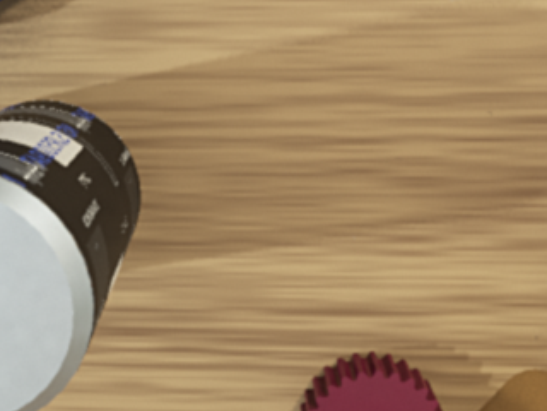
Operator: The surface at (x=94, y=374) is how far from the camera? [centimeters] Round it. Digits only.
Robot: 35
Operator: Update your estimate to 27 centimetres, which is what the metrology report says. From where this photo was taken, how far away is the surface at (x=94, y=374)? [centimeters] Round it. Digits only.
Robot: 27
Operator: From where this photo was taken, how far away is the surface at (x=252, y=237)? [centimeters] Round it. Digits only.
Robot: 26
